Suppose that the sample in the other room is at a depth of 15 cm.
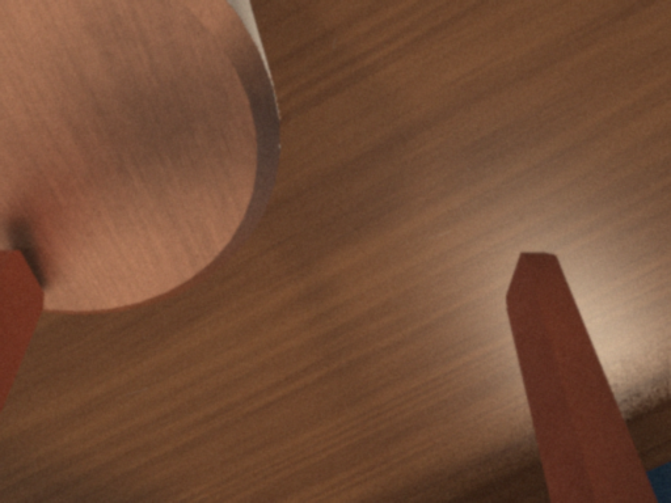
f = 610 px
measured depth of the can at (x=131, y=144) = 9 cm.
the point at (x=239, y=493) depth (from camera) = 33 cm.
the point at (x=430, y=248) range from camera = 26.3 cm.
